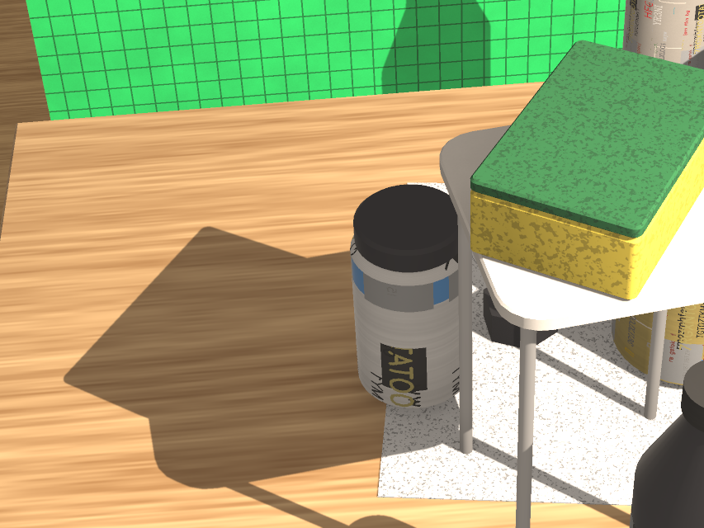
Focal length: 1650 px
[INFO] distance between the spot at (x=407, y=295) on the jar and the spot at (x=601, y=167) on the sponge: 195 millimetres.
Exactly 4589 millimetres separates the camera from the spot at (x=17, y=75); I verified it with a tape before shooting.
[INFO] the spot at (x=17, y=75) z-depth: 4589 millimetres.
